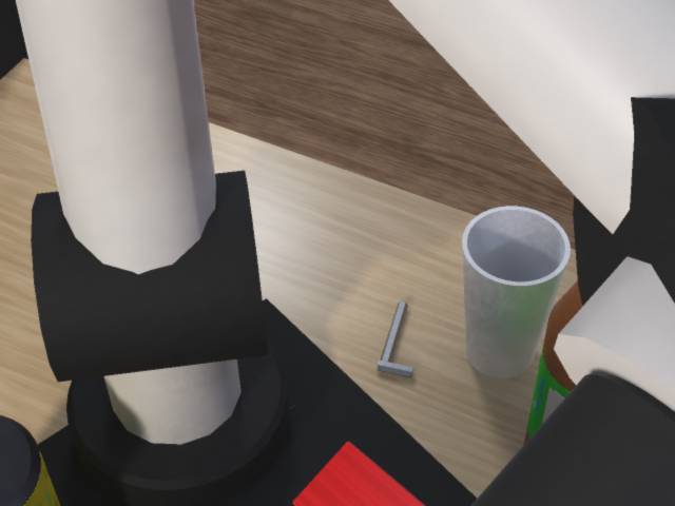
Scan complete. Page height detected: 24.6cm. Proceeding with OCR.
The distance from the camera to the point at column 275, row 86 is 193.4cm.
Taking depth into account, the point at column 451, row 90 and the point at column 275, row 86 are 29cm apart.
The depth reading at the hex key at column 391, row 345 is 78.2cm.
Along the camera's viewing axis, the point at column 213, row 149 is 92.2cm out.
